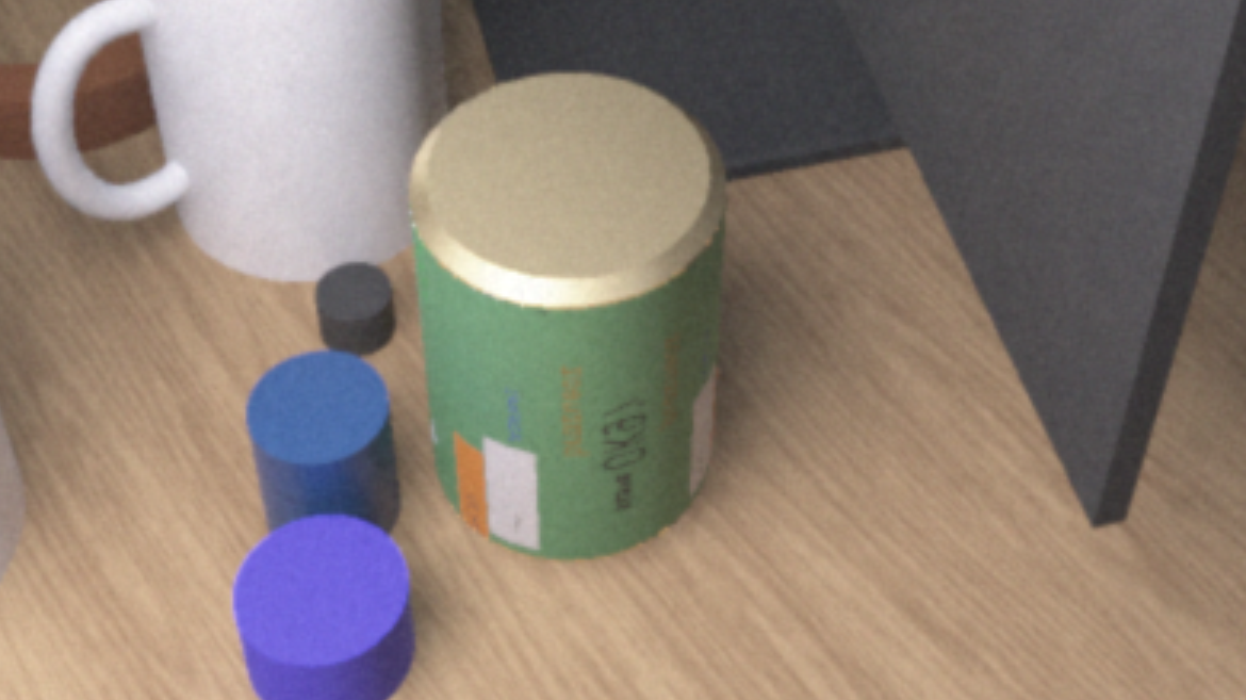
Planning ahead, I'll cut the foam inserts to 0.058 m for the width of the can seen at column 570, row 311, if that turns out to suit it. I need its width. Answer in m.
around 0.069 m

